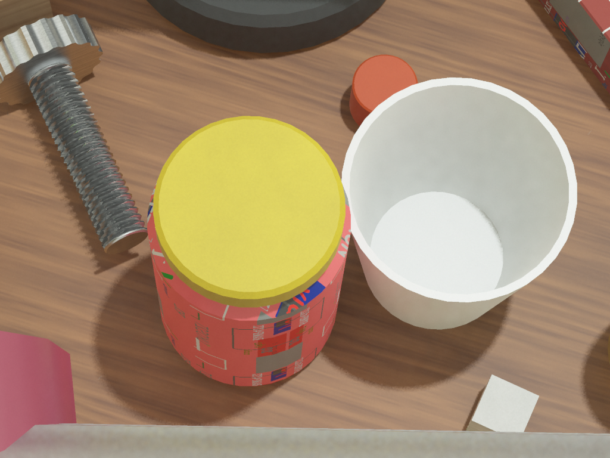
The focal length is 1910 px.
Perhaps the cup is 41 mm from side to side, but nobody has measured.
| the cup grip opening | 87 mm |
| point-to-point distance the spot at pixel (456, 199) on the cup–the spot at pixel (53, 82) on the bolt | 173 mm |
